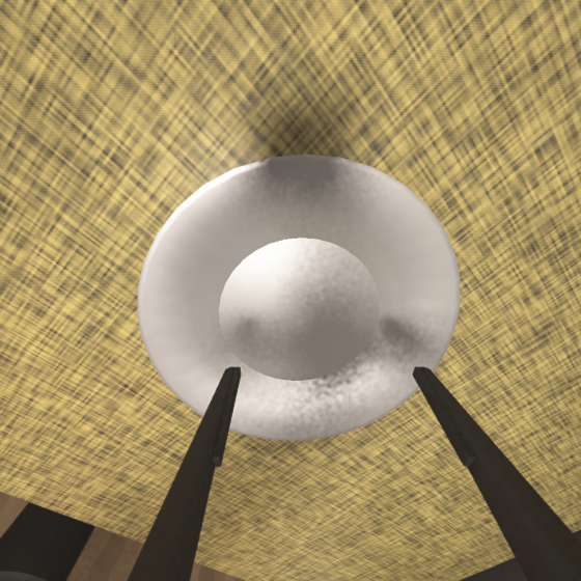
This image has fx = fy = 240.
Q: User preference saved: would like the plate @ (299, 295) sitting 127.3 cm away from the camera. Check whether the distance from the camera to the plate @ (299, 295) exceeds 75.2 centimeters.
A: nope
